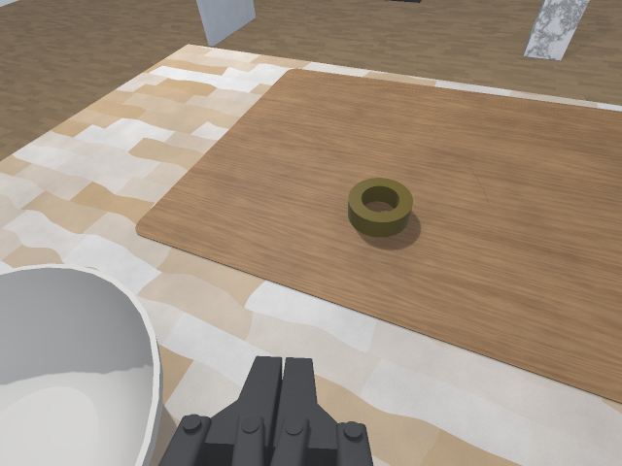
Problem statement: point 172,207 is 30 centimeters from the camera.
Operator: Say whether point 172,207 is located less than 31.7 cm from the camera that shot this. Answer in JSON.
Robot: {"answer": true}
